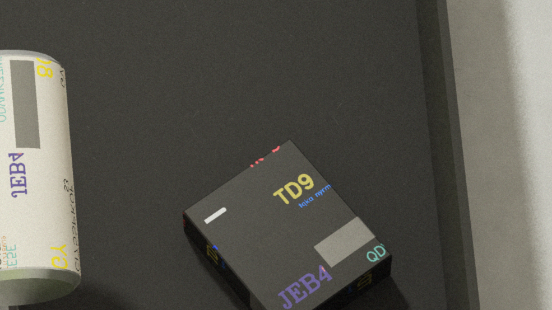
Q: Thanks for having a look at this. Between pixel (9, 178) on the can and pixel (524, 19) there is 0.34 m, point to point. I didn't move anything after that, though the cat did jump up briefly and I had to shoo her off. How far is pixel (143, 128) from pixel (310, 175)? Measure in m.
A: 0.1 m
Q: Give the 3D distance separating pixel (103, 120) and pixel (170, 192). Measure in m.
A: 0.06 m
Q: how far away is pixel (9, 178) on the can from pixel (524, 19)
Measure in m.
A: It comes to 0.34 m.
